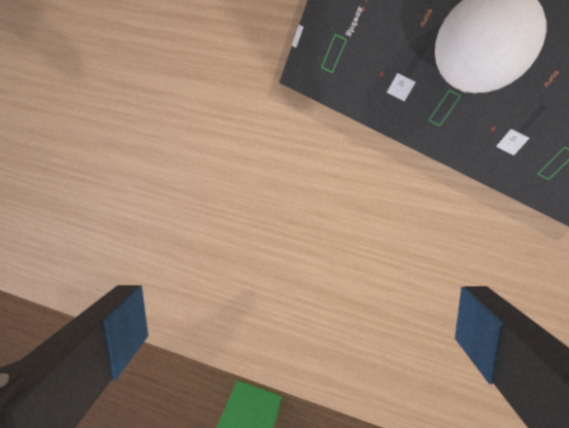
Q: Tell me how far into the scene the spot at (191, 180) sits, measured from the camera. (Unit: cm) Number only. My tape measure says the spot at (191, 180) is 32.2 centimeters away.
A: 32.2
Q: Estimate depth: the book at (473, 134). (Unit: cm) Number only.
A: 21.6
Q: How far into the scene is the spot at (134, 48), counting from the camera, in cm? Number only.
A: 26.8
